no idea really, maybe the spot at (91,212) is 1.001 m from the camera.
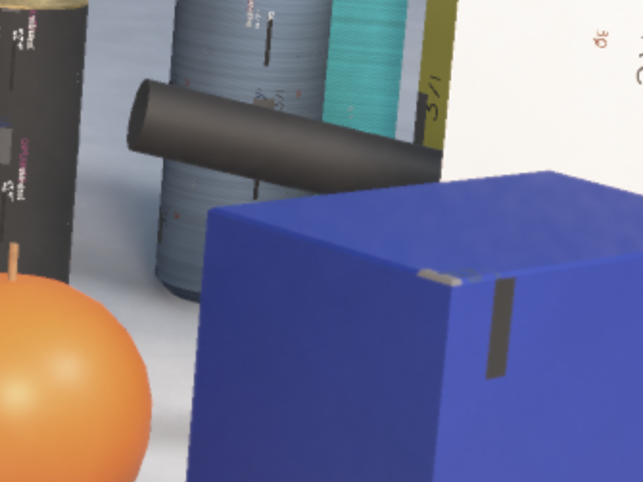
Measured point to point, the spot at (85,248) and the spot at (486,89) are 0.455 m apart.
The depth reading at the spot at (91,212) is 1.273 m.
